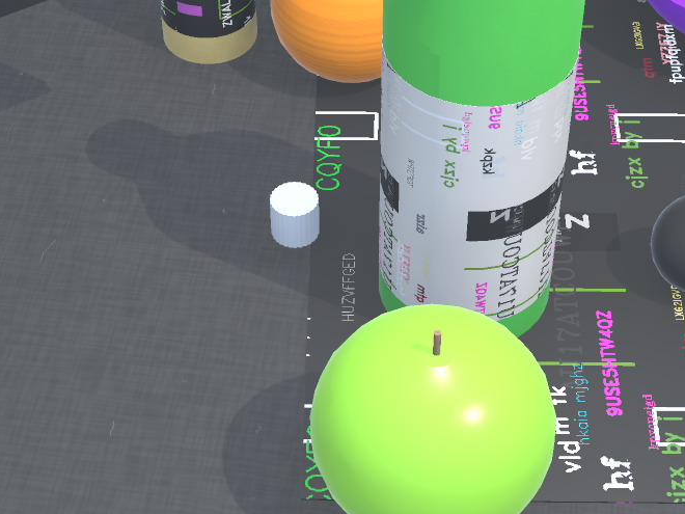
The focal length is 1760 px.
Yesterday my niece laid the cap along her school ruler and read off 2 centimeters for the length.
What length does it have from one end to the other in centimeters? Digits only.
2
